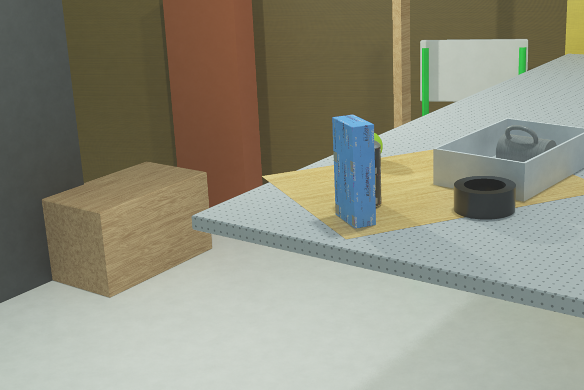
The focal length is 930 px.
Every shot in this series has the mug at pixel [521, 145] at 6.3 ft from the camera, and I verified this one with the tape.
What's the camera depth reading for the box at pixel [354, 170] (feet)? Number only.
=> 5.3
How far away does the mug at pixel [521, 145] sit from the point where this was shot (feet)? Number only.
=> 6.3
